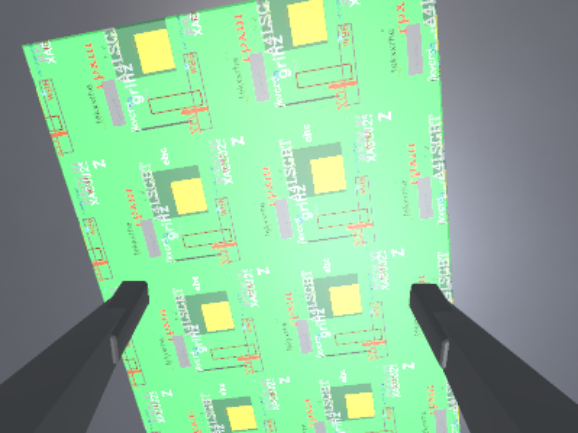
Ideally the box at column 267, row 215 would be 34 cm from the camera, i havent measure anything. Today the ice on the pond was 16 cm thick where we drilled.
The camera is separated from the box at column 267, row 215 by 17.9 cm.
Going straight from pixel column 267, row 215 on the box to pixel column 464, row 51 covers 10.1 cm.
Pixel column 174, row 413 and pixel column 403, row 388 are 10.2 cm apart.
